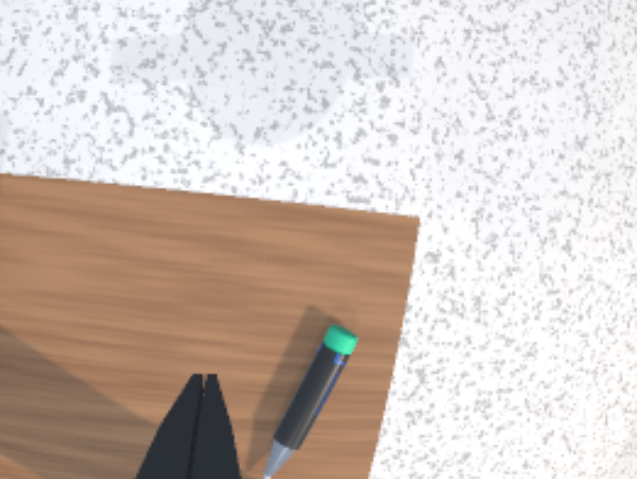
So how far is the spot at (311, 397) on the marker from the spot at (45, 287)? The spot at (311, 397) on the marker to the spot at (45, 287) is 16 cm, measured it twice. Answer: 16 cm
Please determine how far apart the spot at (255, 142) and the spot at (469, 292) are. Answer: 15.7 cm
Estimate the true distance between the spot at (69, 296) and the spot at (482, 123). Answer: 25.7 cm
